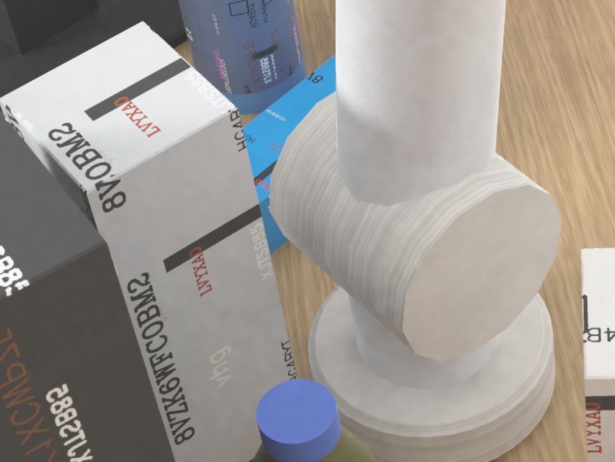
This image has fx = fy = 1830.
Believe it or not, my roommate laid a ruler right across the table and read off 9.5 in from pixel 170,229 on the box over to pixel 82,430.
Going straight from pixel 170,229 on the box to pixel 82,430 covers 9.5 in.
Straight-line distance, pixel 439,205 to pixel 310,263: 11.3 in.
